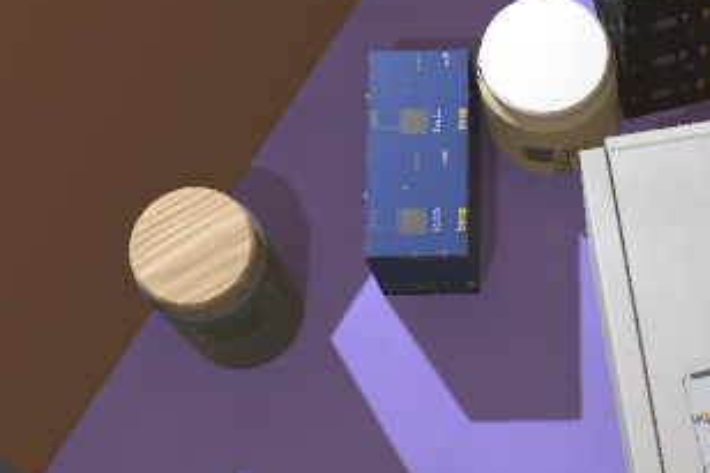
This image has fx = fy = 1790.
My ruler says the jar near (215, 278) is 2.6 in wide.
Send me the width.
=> 2.6 in
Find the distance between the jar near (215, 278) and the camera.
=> around 35.1 in
